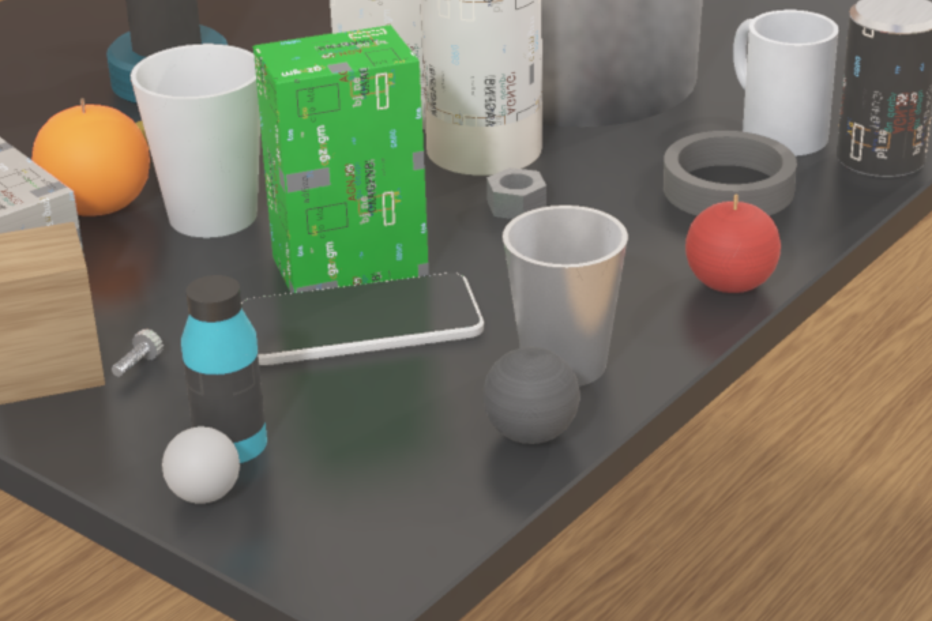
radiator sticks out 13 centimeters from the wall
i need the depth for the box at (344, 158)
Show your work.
True span ≈ 16.7 cm
Edge pixels: (334, 33), (357, 283)
Apparent span = sqrt((357 - 334)^2 + (283 - 33)^2) = 251 px
Focal length ≈ 1820 px
Depth = focal length * true span / apparent span = 1820 * 16.7 / 251 = 121.1 cm
